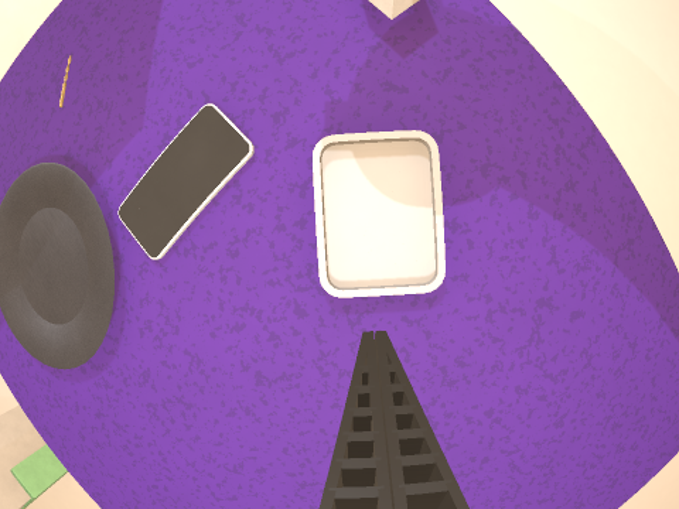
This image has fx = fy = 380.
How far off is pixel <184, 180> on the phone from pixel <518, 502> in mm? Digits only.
495
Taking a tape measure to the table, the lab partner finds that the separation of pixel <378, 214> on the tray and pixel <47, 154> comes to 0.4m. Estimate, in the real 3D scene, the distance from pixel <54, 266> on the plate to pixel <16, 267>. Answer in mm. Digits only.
83
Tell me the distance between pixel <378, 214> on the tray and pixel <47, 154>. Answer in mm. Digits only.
400
